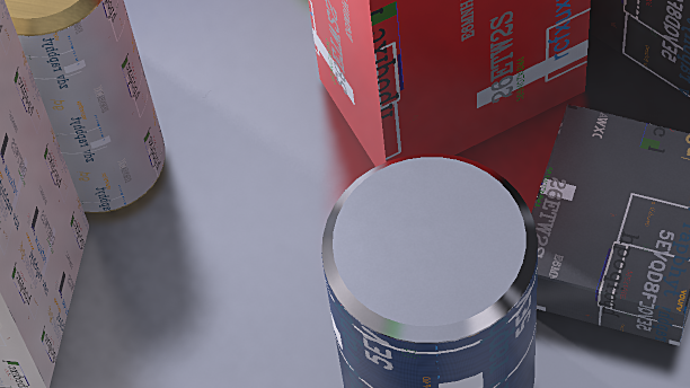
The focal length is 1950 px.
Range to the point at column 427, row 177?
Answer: 67.5 centimeters
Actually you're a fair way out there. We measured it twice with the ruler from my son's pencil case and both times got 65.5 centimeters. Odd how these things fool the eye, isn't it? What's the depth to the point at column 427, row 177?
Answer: 65.5 centimeters
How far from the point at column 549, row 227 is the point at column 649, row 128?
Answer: 5.9 centimeters
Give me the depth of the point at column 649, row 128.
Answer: 75.2 centimeters
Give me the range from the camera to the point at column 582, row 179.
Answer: 74.2 centimeters
